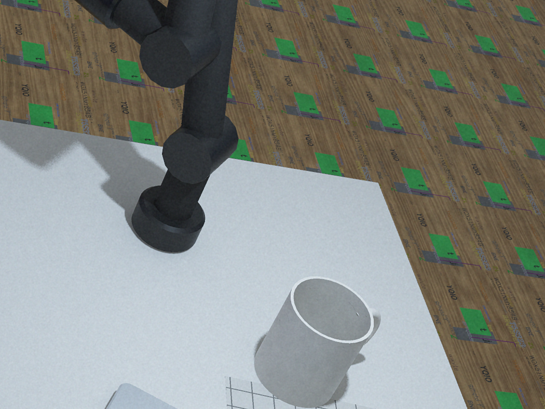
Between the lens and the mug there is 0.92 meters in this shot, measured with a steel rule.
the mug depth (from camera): 0.92 meters
